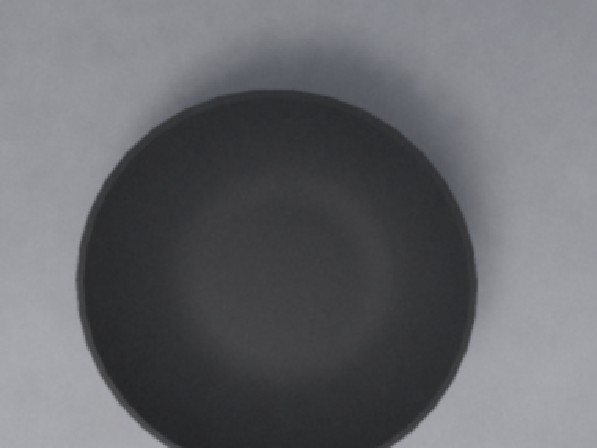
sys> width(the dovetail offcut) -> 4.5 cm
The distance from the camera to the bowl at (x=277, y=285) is 25.8 cm.
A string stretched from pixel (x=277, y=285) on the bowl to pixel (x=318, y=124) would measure 7 cm.
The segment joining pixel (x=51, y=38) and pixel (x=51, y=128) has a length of 3.5 cm.
